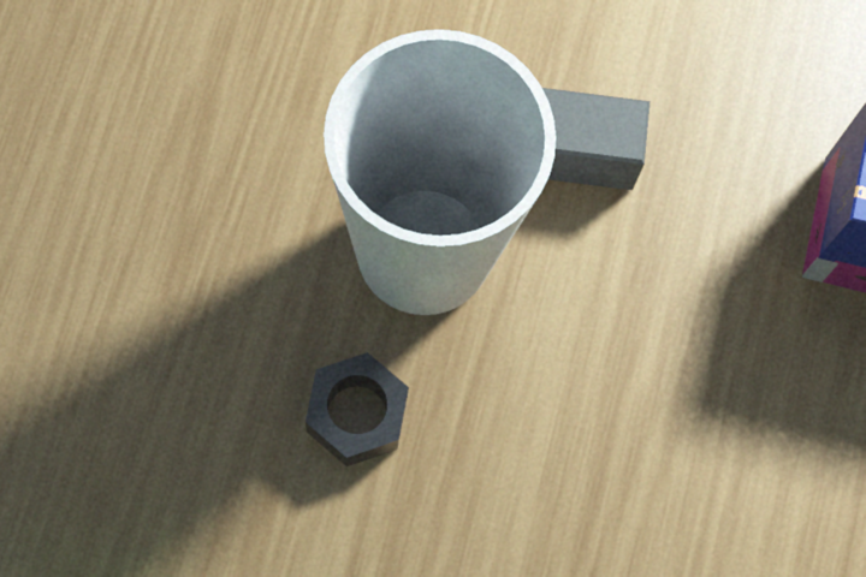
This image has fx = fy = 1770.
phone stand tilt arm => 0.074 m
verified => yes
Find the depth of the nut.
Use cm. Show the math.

True size ≈ 3.2 cm
Opposite edges: (310, 400), (402, 418)
Size in pixels = √((402 - 310)² + (418 - 400)²) = 94 px
Distance from the camera = focal length × true size / size in pixels = 1770 × 3.2 / 94 = 60.3 cm
